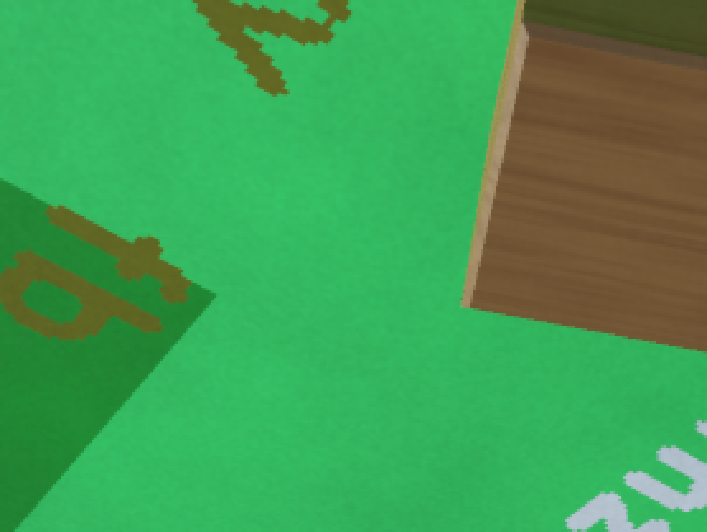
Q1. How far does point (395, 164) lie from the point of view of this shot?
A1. about 12.2 cm

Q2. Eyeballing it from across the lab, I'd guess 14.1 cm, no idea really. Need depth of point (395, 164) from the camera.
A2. about 12.2 cm

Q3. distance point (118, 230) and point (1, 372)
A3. about 2.7 cm

